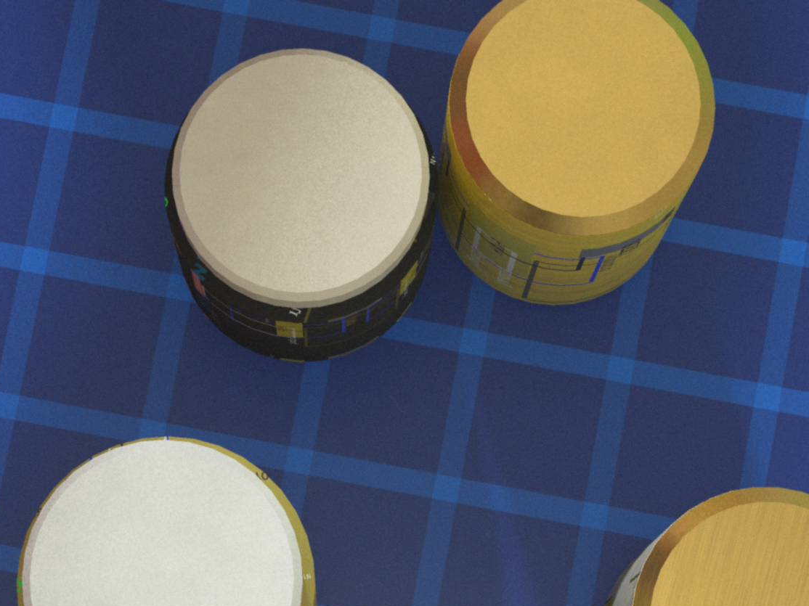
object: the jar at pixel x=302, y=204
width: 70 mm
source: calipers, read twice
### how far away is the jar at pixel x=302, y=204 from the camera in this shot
Approximately 884 mm

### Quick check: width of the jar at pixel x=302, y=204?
70 mm

